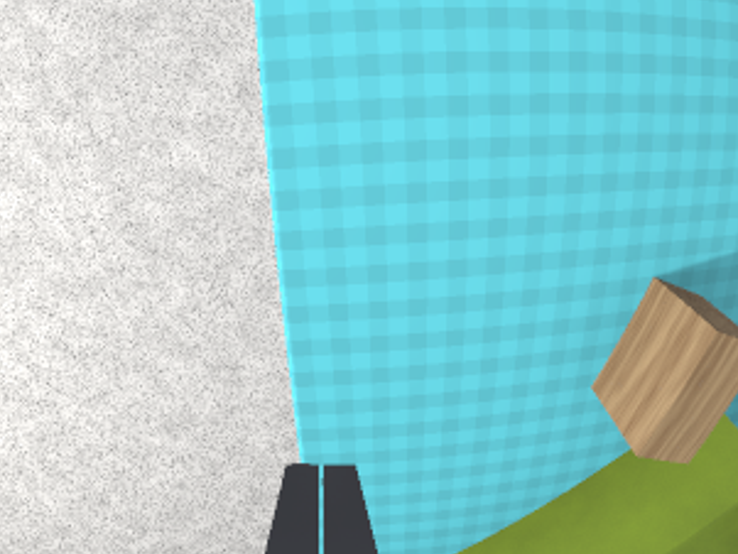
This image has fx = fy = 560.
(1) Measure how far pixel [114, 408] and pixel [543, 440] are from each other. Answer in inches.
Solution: 52.9
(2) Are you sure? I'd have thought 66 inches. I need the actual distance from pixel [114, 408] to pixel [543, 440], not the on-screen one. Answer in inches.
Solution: 52.9
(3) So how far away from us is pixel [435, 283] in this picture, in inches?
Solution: 8.6
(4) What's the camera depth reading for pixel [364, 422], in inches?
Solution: 9.7
